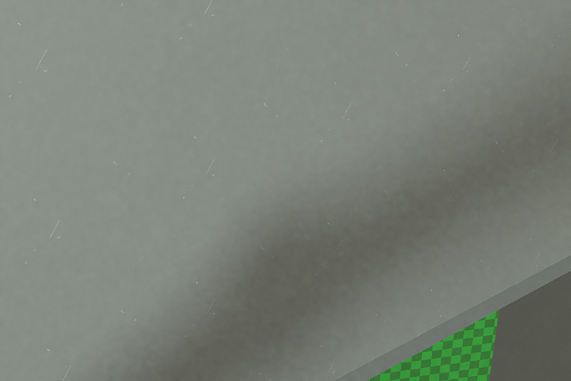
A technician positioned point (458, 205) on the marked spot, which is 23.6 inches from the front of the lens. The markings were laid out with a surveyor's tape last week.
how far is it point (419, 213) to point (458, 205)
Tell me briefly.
Straight line: 1 inch.
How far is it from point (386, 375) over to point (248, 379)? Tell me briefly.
Straight line: 31.3 inches.
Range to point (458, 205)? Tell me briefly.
It's 23.6 inches away.
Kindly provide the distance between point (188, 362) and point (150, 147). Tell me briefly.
4 inches
